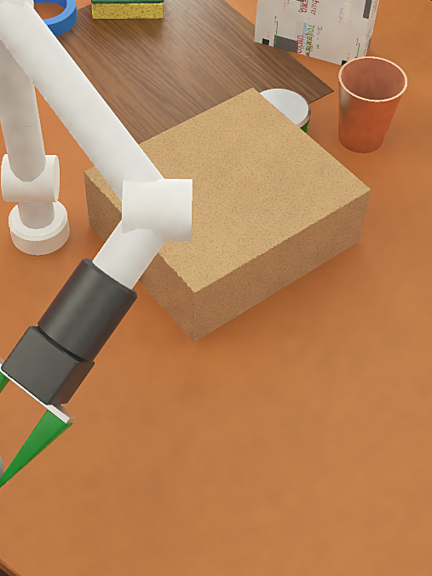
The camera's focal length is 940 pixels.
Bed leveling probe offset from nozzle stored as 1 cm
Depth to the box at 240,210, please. 106.7 cm
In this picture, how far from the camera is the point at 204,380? 104.3 cm
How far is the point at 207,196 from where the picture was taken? 107.9 cm
